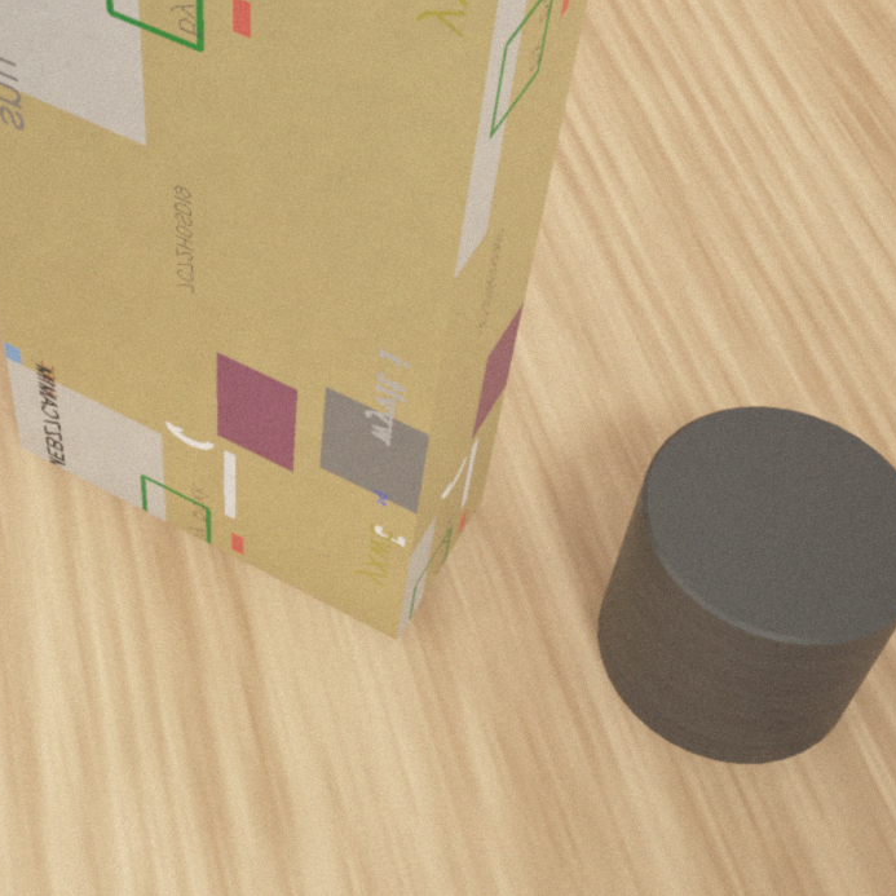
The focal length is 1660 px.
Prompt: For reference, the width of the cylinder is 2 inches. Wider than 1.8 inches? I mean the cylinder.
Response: yes

